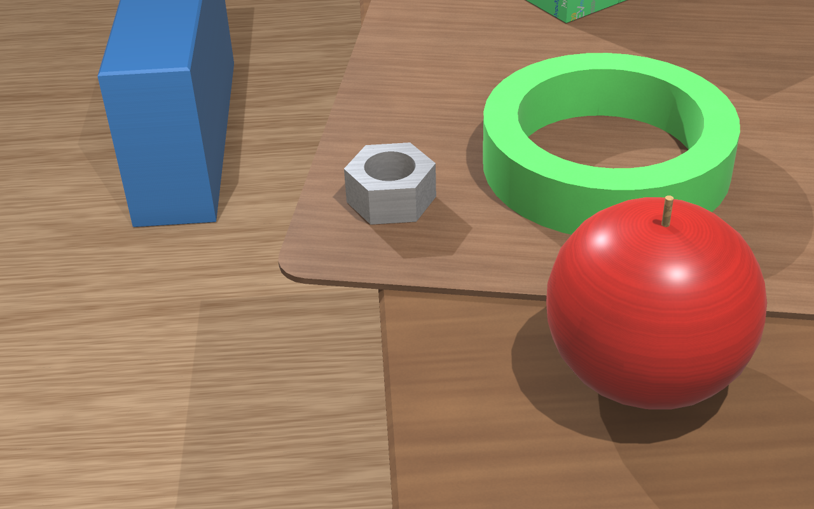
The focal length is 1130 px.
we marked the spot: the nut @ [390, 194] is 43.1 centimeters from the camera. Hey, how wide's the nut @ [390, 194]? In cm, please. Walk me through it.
Depth ~ 43.1 cm (given)
Endpoints: (345, 186), (435, 180)
Size in pixels = sqrt((435 - 345)**2 + (186 - 180)**2) = 90 px
Physical size = depth * size in pixels / focal length = 43.1 * 90 / 1130 = 3.4 cm
